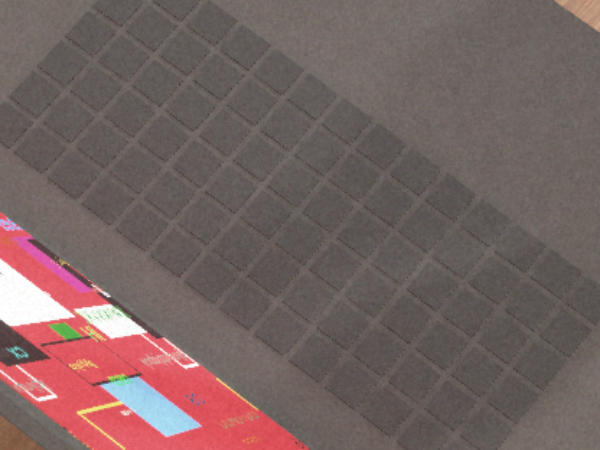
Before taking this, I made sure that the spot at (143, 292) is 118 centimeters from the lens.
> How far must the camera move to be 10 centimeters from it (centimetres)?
108 centimeters
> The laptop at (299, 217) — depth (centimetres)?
119.6 centimeters
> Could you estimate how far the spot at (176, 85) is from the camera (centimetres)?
121.6 centimeters
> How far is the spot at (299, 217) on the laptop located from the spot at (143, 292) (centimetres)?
7.5 centimeters
